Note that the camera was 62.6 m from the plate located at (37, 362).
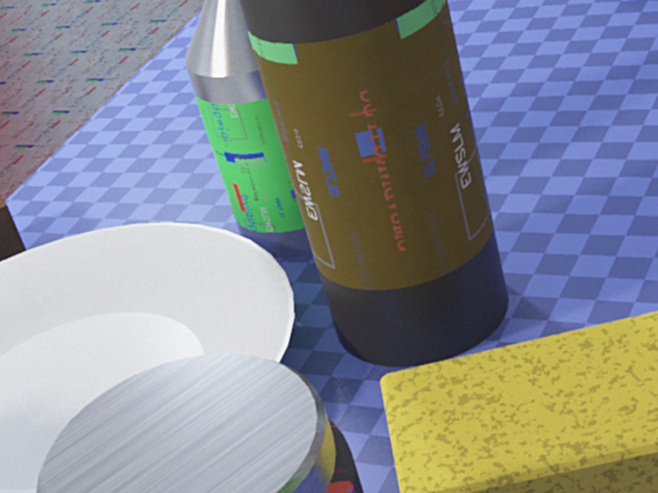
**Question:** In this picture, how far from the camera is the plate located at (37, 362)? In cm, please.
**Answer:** It looks closer to 62.6 centimeters, so I'd double-check that 62.6 m.

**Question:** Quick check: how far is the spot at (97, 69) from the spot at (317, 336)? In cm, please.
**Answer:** 273.6 centimeters.

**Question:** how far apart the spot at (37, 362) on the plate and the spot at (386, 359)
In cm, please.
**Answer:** 17.2 centimeters.

